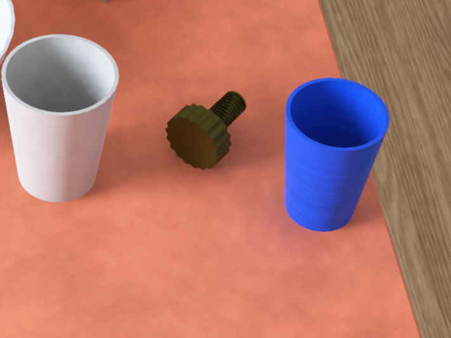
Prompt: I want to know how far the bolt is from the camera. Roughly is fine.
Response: Roughly 121cm

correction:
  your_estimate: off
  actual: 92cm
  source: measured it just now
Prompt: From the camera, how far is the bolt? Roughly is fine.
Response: 92cm

